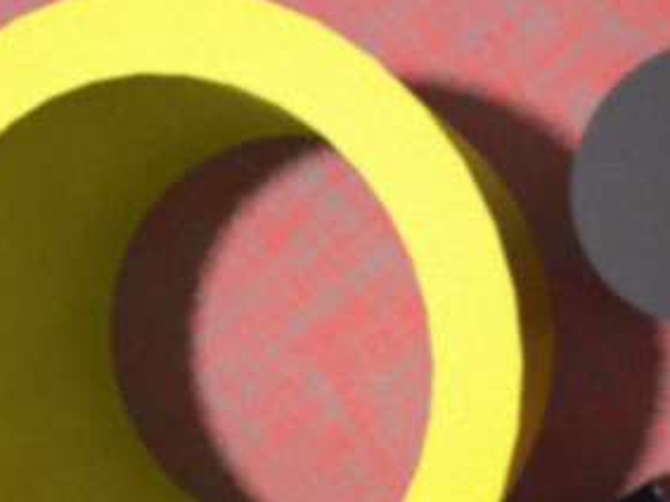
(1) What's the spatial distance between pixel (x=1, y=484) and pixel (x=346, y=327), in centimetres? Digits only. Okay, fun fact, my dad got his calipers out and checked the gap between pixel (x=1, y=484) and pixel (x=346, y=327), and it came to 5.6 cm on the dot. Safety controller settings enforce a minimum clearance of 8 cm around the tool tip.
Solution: 5.6
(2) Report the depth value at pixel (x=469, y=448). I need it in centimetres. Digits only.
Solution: 9.4
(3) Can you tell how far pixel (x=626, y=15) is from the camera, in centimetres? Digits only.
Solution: 13.2
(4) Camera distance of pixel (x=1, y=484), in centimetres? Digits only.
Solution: 12.5
